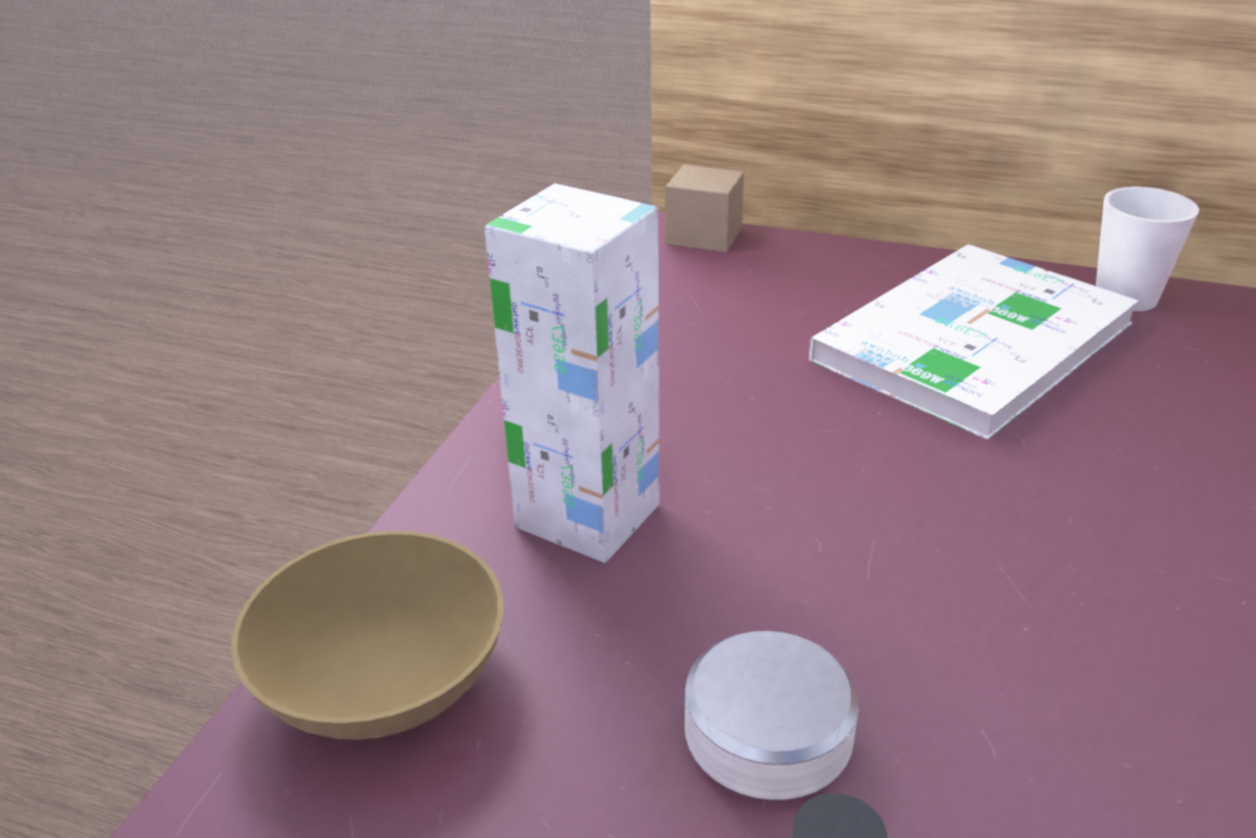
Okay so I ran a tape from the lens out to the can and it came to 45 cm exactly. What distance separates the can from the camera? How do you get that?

Depth: about 45.0 cm, as given
Answer: 45.0 cm
